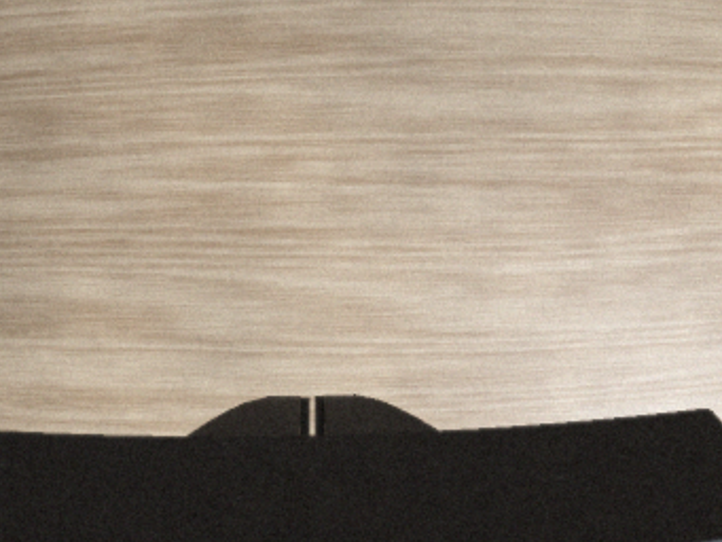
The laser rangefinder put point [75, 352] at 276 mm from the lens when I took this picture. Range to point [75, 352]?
276 mm
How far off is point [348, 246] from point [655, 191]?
Approximately 110 mm
